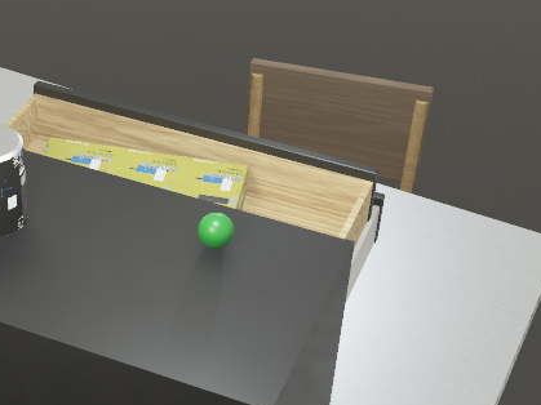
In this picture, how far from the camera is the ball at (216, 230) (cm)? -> Its depth is about 130.2 centimetres.
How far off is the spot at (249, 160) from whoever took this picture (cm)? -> About 153.2 centimetres.
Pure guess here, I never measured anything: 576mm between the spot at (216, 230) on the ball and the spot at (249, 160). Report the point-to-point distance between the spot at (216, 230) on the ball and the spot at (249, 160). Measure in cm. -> Roughly 24.7 centimetres in a straight line.
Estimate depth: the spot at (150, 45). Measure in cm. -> It's roughly 443.9 centimetres from the lens.
